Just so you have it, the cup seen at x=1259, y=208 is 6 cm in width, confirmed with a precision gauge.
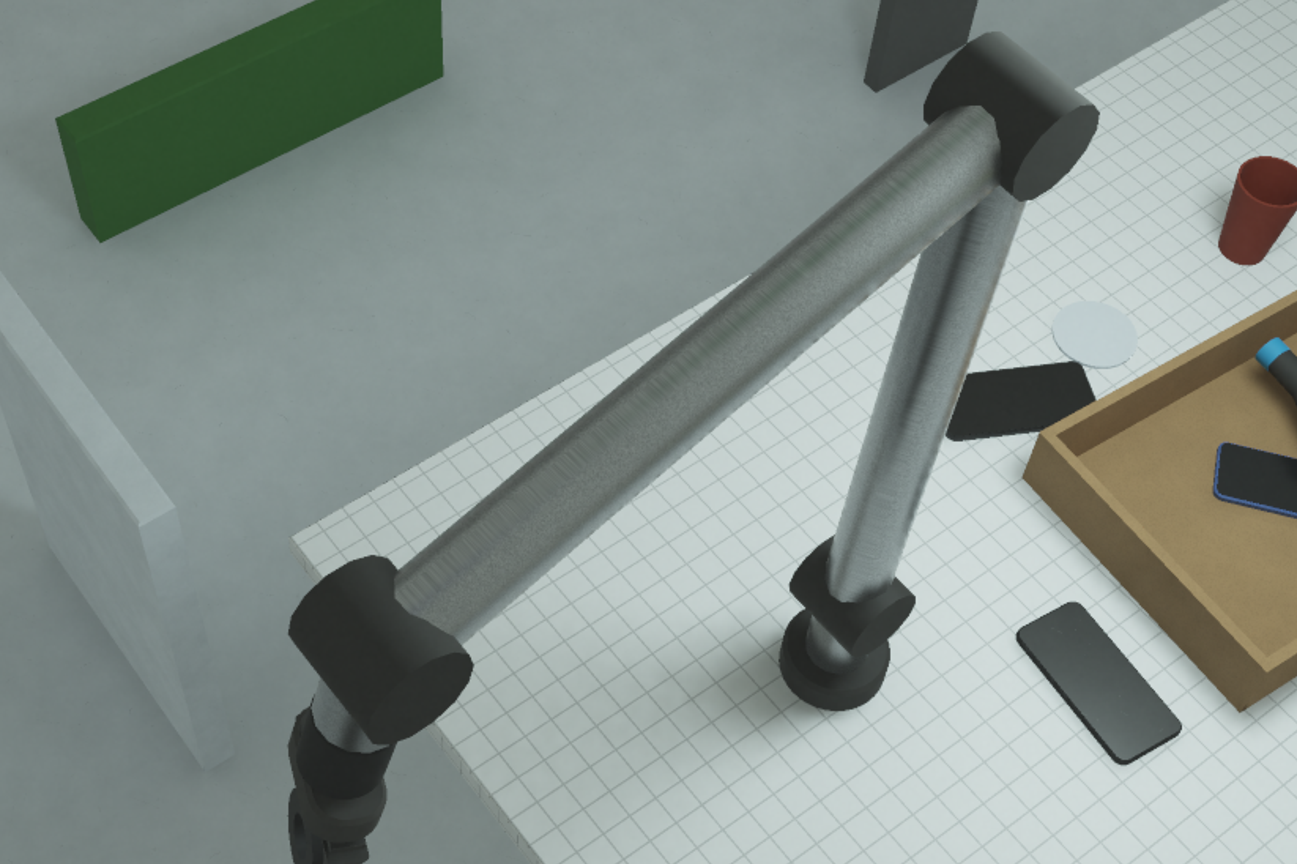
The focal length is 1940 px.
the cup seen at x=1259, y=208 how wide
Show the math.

Actual size ≈ 6.0 cm (your figure)
So the width is 6.0 cm.
